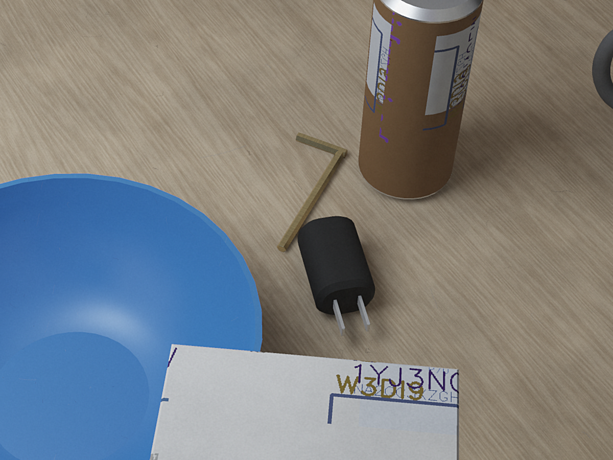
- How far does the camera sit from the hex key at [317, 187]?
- Roughly 65.2 cm
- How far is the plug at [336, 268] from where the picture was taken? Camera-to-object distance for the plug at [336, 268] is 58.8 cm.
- 58.8 cm
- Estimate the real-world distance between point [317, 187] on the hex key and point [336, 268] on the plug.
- Roughly 7.7 cm
